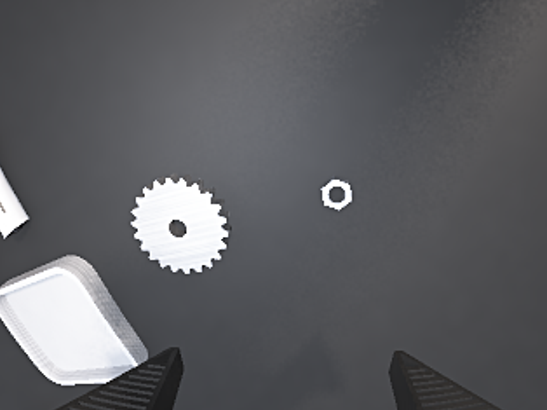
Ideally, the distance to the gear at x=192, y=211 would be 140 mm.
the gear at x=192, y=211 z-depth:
161 mm
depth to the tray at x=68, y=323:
208 mm
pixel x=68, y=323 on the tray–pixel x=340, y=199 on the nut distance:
207 mm
